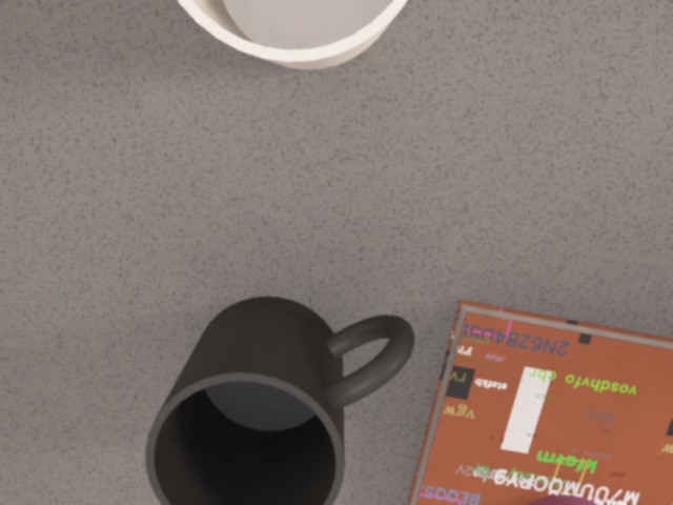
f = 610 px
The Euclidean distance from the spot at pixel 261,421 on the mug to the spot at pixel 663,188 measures 8 in.
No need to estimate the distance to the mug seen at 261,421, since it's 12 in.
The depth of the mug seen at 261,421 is 12 in.
